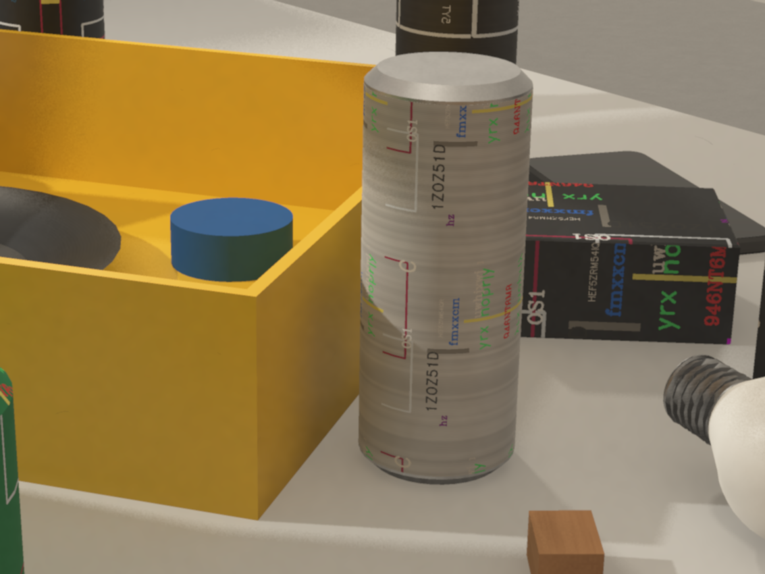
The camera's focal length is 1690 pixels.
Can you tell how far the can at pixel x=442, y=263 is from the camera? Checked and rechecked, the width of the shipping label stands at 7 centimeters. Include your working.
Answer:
Real span: about 5.2 cm
Opposite edges: (361, 264), (523, 272)
Apparent span = sqrt((523 - 361)^2 + (272 - 264)^2) = 162 px
Distance from the camera = focal length * real span / apparent span = 1690 * 5.2 / 162 = 54.2 cm
